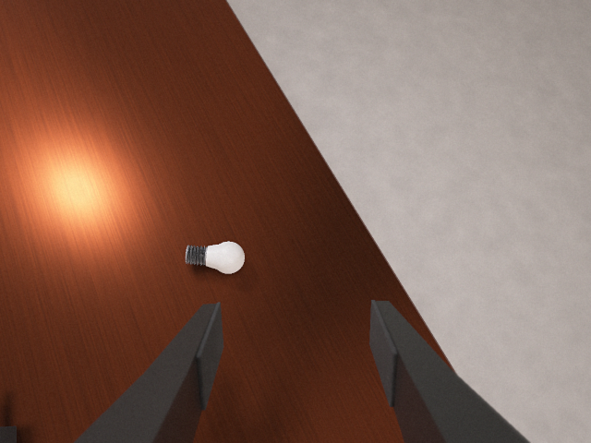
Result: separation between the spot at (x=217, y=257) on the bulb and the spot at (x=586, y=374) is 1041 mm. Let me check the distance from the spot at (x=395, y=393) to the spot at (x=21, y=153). Approx. 273 mm.
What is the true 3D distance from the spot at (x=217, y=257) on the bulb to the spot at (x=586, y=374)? 1041 mm.
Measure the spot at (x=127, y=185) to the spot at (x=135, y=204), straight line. Approx. 16 mm.
